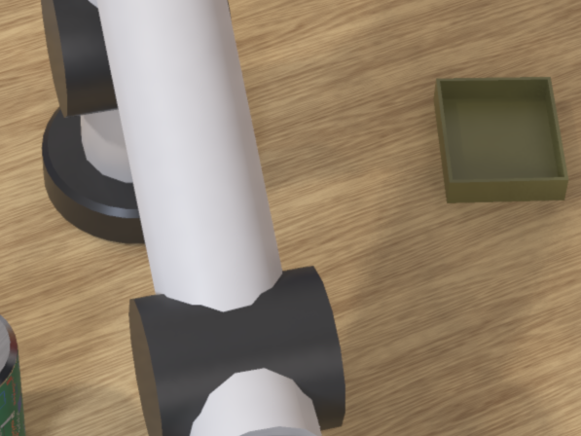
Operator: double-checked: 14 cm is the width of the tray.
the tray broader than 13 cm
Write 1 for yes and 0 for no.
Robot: 1
